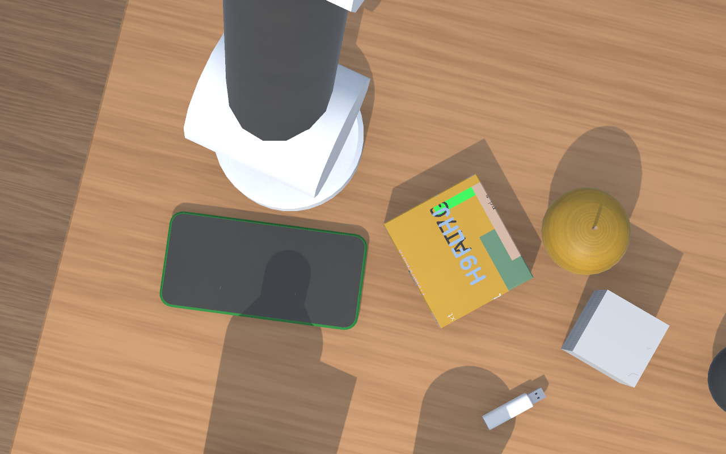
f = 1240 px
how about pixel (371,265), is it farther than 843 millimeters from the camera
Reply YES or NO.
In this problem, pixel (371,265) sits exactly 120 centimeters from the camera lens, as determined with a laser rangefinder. YES
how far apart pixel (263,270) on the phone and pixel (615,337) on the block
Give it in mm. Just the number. 336
